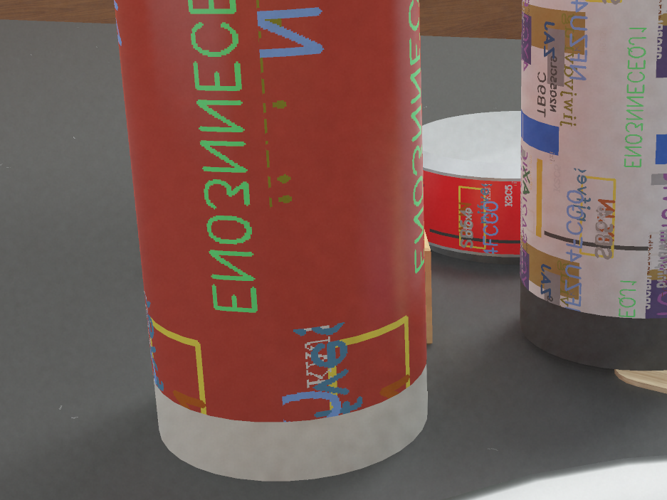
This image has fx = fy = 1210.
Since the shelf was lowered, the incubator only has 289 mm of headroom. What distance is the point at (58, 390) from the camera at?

Around 327 mm.

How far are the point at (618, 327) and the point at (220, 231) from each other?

Around 117 mm.

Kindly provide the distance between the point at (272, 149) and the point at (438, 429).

Around 88 mm.

